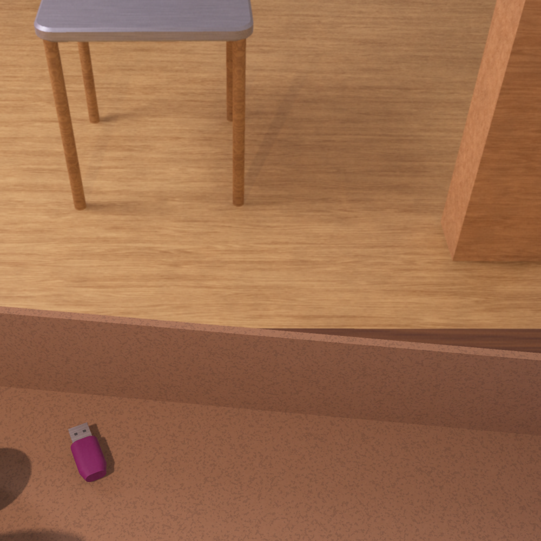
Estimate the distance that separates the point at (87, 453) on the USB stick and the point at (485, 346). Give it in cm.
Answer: 28.2 centimetres.
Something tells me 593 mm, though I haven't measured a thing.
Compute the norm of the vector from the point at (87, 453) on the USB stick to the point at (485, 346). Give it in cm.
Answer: 28.2 centimetres.
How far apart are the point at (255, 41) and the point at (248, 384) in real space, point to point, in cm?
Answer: 213.4 centimetres.
